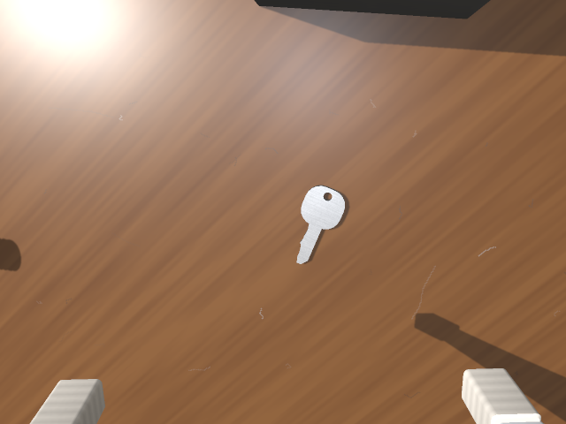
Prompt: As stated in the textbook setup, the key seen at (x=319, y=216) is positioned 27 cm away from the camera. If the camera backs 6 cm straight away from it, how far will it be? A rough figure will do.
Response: 33 cm

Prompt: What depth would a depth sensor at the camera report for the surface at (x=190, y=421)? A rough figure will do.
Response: 31 cm

